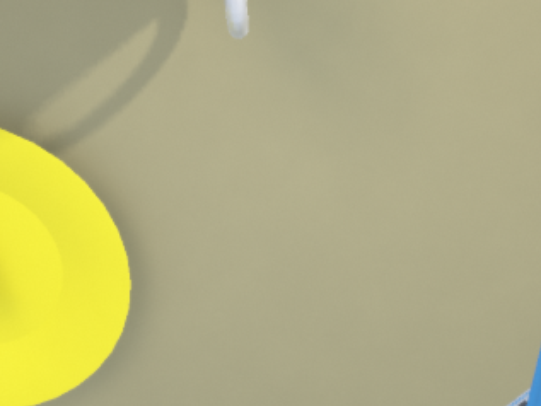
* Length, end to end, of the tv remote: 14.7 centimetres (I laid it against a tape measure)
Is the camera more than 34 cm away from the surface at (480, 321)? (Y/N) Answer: Y.
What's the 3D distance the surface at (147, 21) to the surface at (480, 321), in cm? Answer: 30.1 cm.
